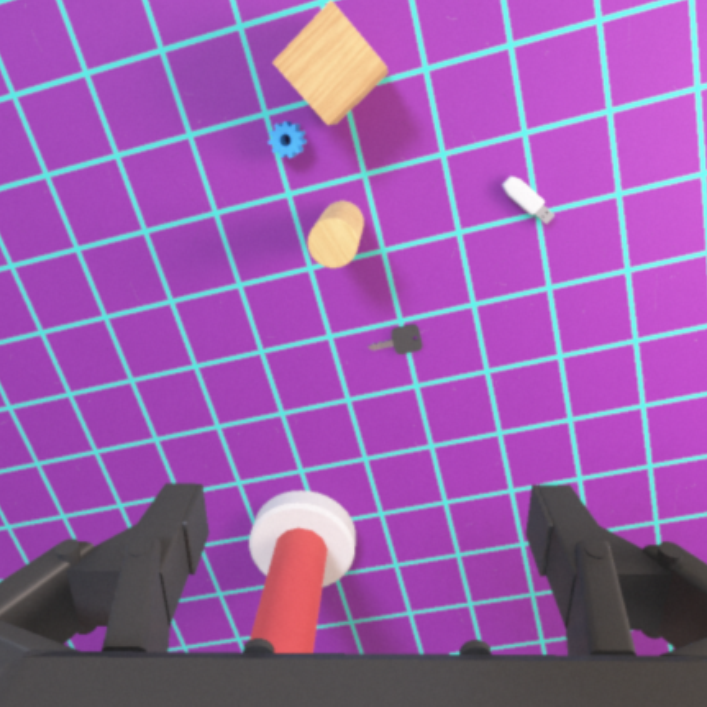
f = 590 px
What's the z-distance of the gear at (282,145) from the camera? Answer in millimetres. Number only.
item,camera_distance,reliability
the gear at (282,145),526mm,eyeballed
390
